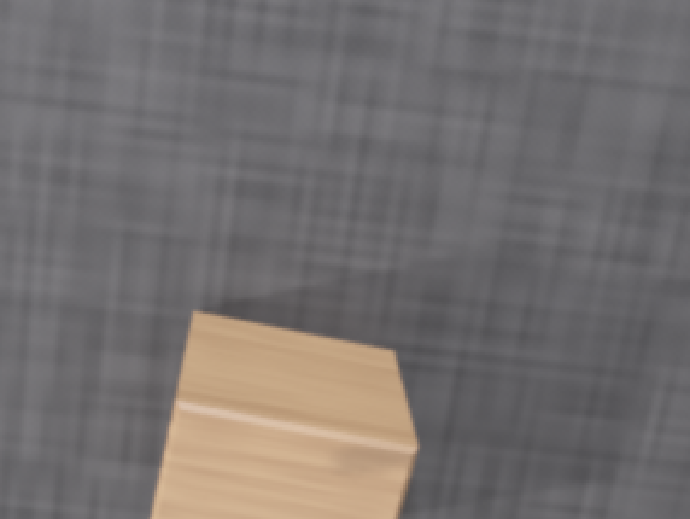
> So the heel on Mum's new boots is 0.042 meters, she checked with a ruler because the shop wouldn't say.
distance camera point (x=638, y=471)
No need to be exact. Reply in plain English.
Its depth is about 0.27 meters.
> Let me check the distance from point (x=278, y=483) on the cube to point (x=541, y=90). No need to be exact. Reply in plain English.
My estimate is 0.1 meters.
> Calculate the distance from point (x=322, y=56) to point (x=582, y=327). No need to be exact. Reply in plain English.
About 0.09 meters.
